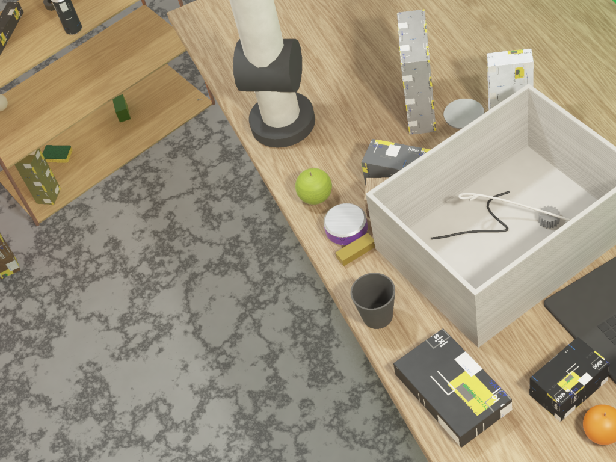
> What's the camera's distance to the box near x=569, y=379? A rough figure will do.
6ft
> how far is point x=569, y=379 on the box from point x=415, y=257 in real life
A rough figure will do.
1ft
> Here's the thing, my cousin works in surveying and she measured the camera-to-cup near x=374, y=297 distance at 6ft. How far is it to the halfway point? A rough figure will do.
3ft
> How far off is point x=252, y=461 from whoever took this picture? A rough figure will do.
9ft
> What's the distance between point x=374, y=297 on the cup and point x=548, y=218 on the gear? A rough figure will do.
1ft
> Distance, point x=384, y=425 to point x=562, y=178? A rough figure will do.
3ft
